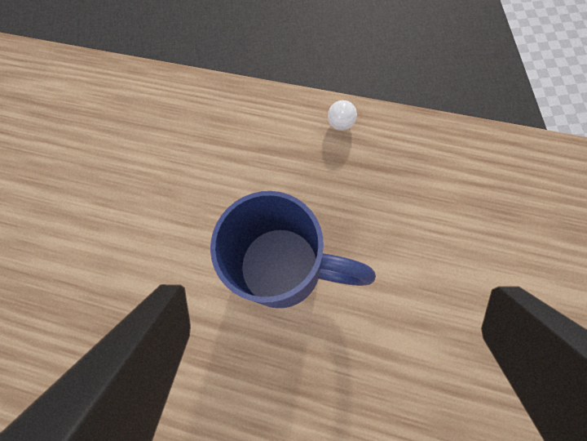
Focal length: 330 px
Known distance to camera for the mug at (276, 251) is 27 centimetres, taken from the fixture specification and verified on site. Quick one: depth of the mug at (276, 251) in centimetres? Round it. 27
